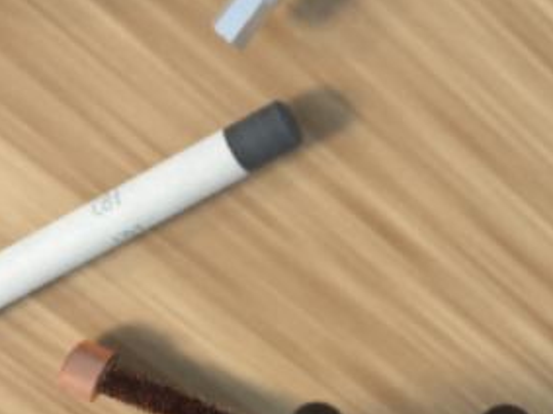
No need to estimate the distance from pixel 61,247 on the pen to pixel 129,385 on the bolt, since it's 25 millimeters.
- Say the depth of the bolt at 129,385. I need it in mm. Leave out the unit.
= 115
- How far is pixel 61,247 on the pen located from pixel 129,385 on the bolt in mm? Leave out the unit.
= 25
